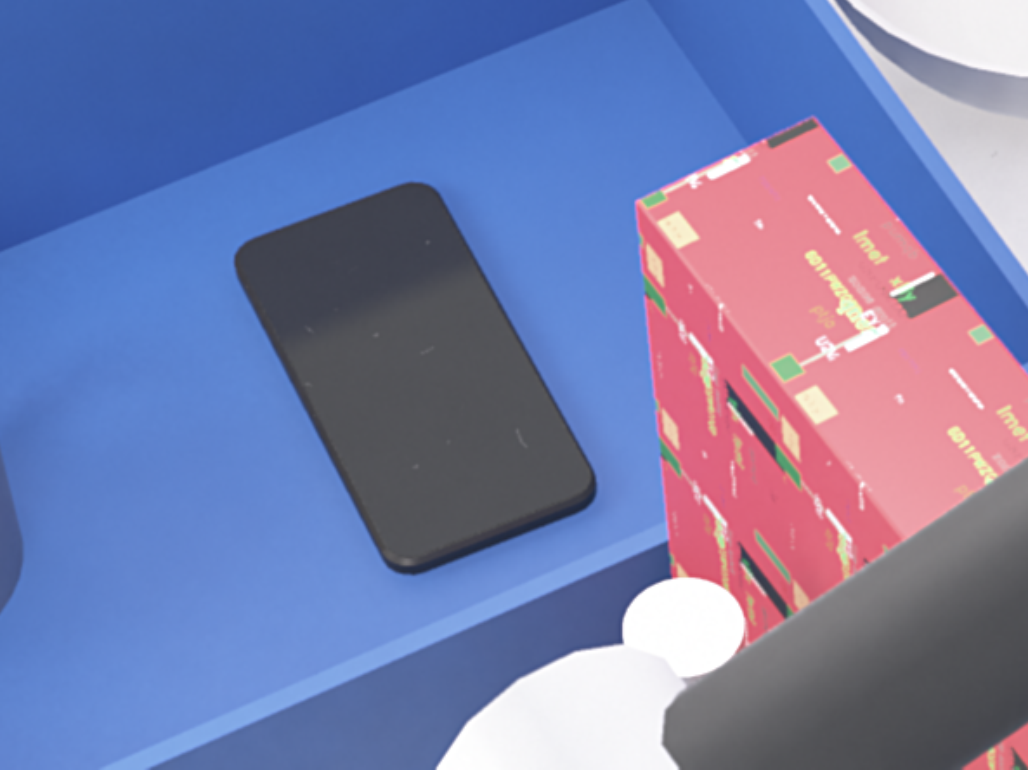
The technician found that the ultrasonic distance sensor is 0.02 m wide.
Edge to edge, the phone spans 0.07 m.
